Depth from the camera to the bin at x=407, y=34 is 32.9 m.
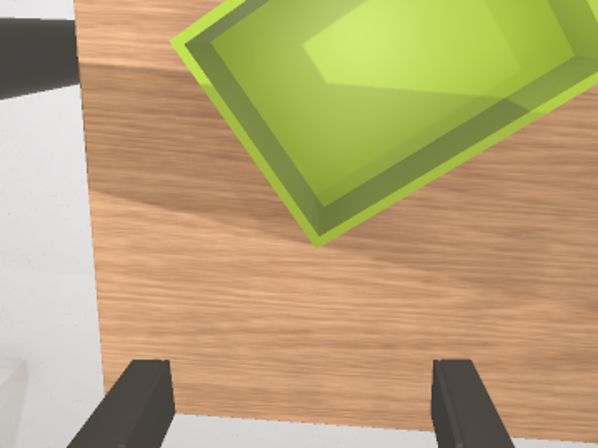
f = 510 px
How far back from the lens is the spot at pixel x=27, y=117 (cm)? Its depth is about 132.6 cm.
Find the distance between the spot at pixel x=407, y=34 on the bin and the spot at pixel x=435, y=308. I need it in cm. Estimated: 21.3 cm.
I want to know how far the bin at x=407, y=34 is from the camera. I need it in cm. About 32.9 cm, going by the photo. Is 32.9 m a typo?
